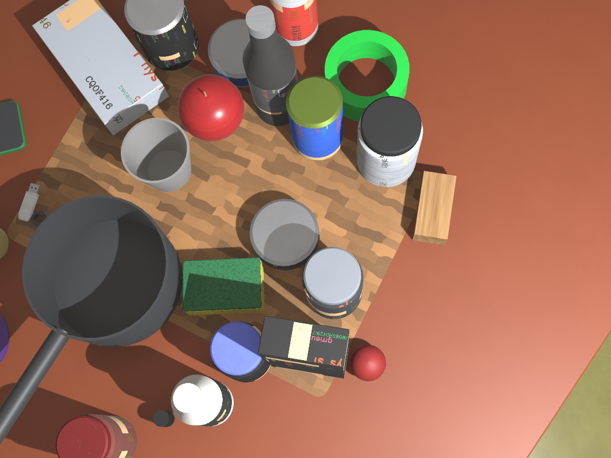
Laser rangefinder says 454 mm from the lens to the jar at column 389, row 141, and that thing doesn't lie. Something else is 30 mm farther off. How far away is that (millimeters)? 484 mm
